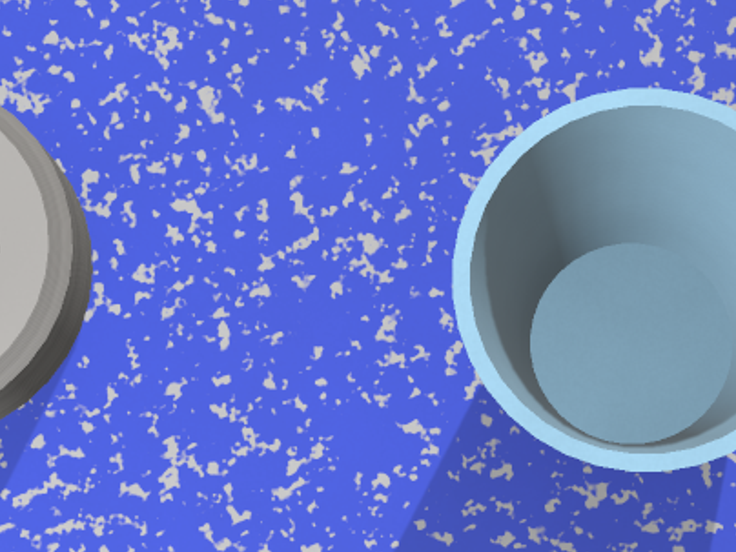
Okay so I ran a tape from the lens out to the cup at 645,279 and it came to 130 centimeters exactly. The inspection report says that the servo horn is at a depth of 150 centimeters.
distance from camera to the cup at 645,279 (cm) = 130
